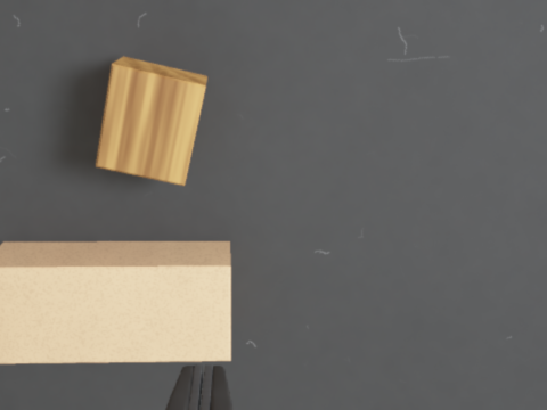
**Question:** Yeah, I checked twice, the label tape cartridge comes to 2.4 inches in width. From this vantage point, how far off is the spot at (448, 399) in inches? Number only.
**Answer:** 13.1

